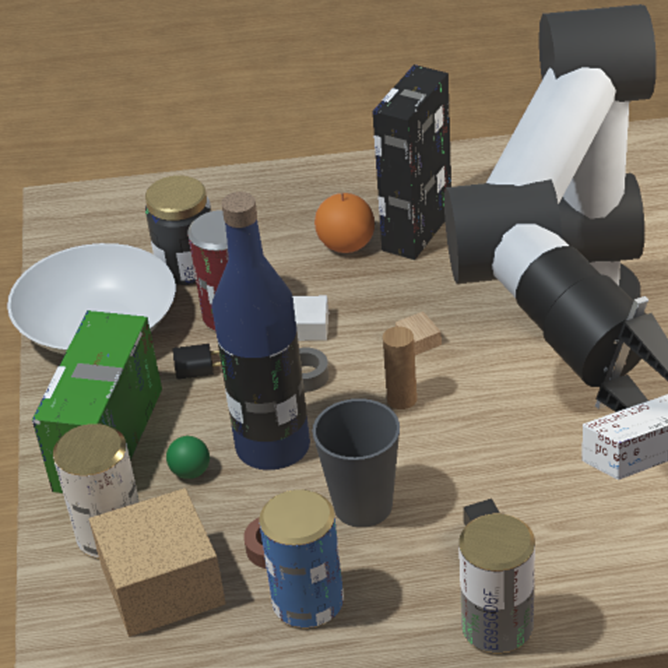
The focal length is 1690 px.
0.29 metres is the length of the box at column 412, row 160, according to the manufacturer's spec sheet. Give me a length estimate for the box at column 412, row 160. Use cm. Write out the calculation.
Physical span ≈ 29.0 cm (from the question)
Answer: 29.0 cm
